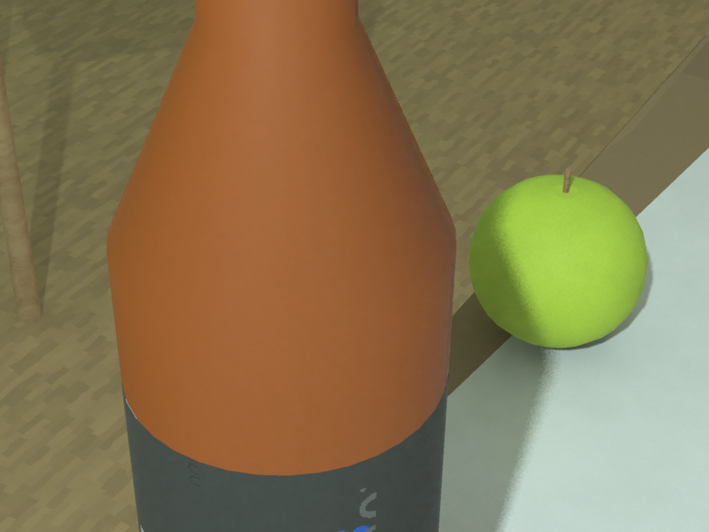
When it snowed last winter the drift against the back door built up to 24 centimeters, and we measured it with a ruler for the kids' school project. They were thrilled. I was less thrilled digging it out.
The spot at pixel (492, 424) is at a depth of 52.1 centimeters.
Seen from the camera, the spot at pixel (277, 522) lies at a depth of 29.3 centimeters.
